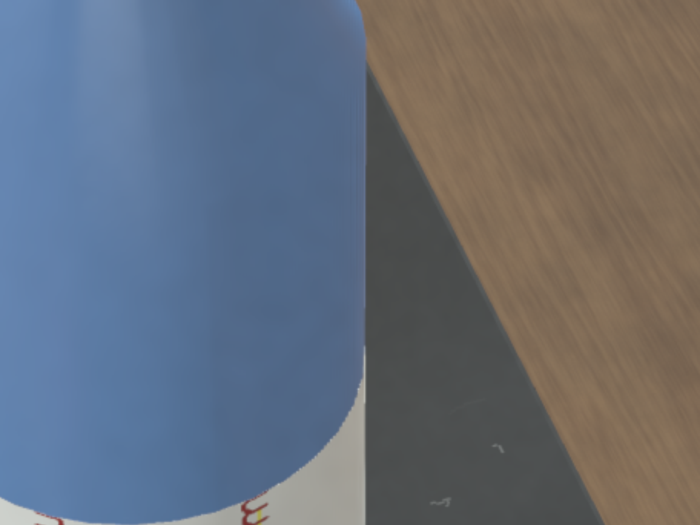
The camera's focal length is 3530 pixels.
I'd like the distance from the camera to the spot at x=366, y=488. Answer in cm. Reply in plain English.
86.1cm or so.
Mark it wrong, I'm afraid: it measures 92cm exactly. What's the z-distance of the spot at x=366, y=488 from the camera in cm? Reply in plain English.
I'll go with the given 92cm.
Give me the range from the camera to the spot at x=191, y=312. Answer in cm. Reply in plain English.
65.3cm from the camera.
